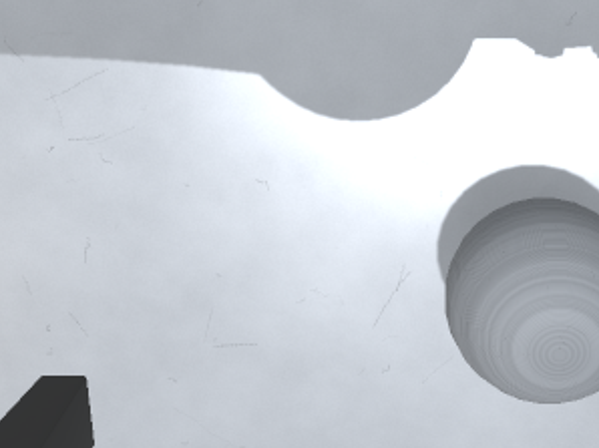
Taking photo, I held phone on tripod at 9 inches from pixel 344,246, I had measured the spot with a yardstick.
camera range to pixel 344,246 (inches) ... 9
